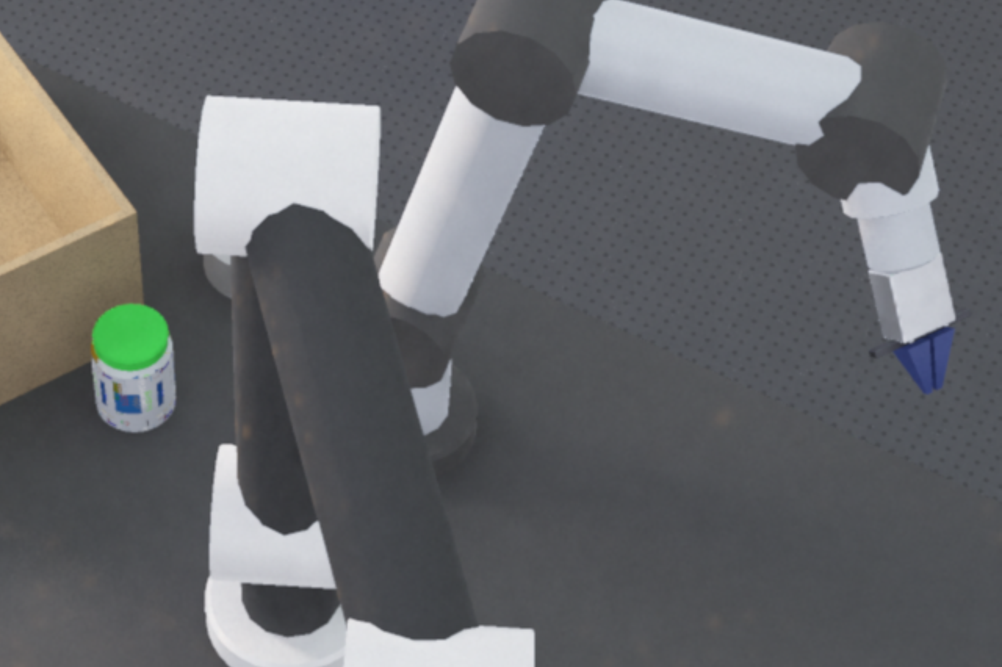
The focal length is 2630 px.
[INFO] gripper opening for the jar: 0.07 meters
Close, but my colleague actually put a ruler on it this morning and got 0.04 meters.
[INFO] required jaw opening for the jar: 0.04 meters
